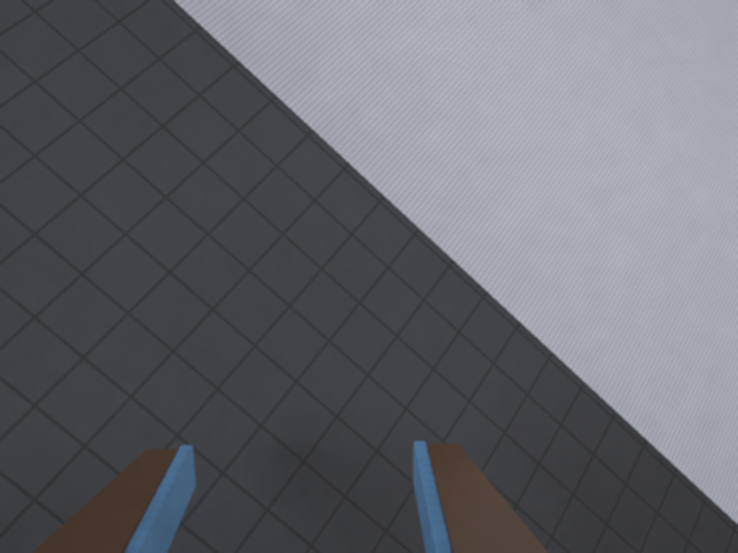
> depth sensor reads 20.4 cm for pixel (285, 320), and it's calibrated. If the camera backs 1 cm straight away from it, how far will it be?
21.4 cm
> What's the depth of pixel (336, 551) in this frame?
19.2 cm
